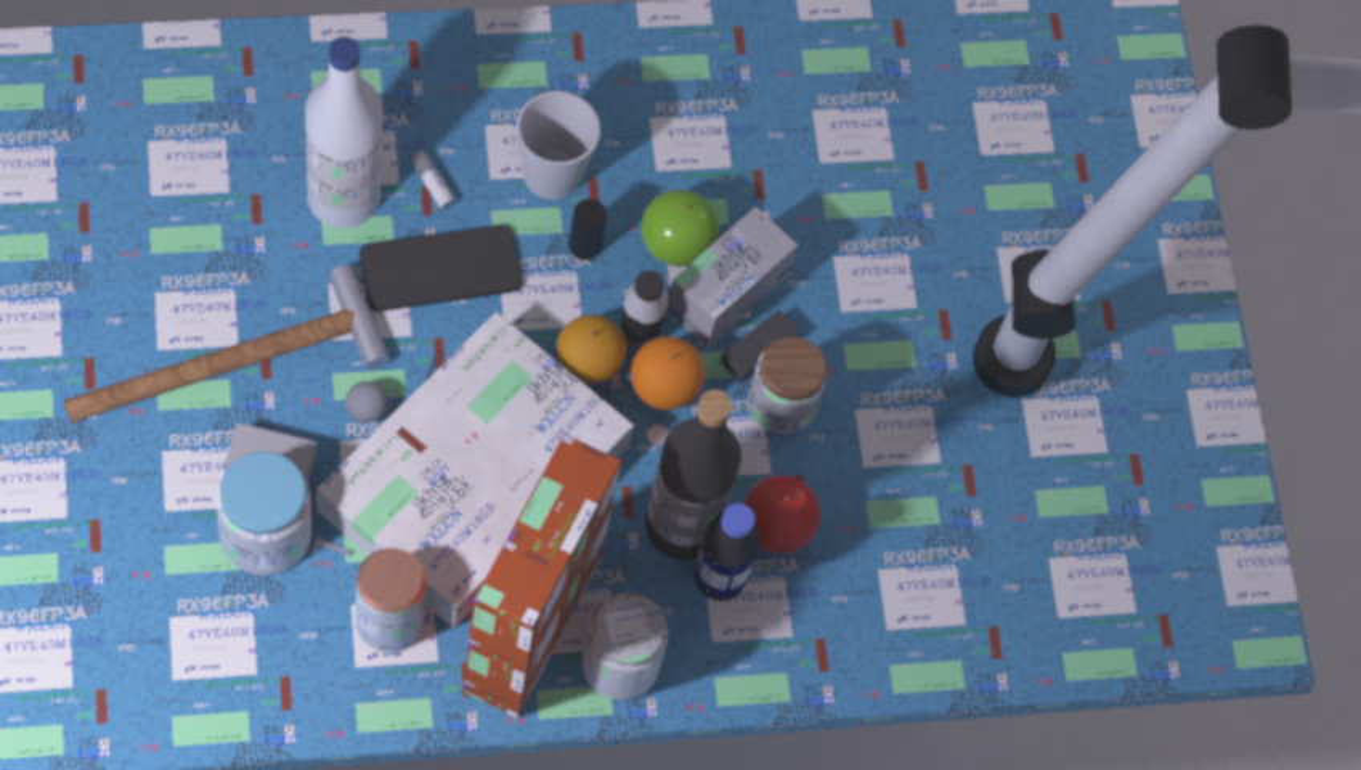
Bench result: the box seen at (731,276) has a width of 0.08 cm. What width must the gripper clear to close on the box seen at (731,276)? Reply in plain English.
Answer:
It looks closer to 0.08 m, so I'd double-check that 0.08 cm.
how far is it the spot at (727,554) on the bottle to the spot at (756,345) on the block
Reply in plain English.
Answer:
Around 0.29 m.
